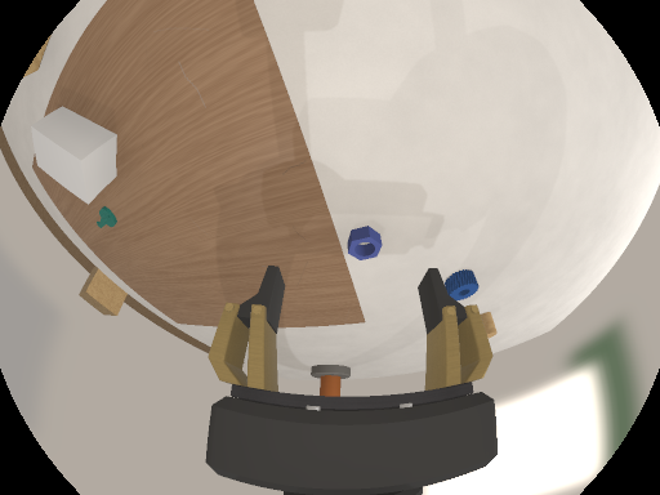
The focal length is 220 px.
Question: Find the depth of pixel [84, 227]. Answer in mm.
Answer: Close to 136 mm.

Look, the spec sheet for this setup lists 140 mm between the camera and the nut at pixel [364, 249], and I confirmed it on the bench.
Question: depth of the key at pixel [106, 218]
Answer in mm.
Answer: The camera is 121 mm from the key at pixel [106, 218].

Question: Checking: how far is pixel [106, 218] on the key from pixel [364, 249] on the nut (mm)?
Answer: It comes to 226 mm.

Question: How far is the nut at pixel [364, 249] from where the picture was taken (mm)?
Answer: 140 mm, as you mentioned.

